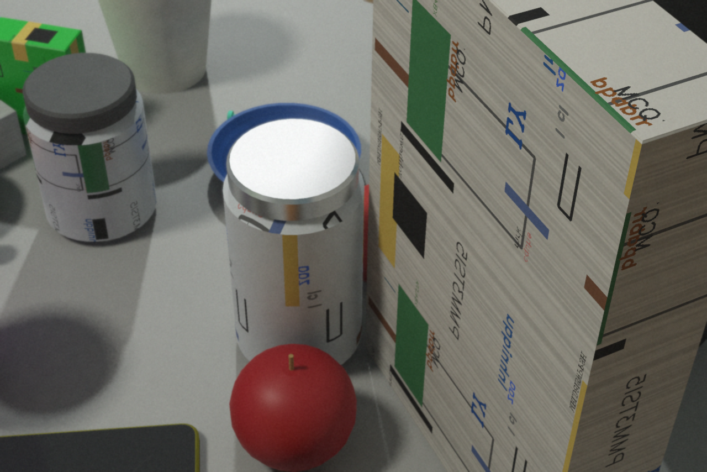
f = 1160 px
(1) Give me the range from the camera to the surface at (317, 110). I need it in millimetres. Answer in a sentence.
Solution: The camera is 835 millimetres from the surface at (317, 110).
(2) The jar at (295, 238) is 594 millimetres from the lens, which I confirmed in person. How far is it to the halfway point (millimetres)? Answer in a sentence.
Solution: That comes to 297 millimetres.
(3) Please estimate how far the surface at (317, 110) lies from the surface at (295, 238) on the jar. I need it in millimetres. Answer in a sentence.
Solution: I get 257 millimetres.
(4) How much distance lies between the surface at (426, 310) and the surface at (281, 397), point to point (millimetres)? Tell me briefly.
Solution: Straight line: 86 millimetres.
